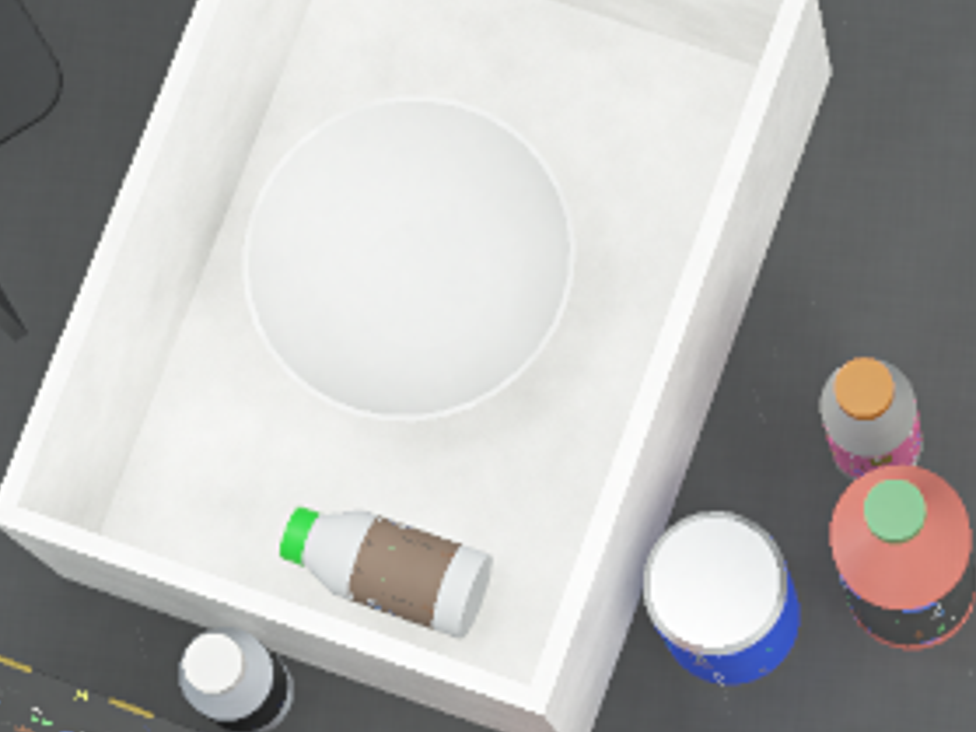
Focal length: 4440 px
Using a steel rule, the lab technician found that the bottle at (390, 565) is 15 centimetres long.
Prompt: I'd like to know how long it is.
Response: 15 centimetres.

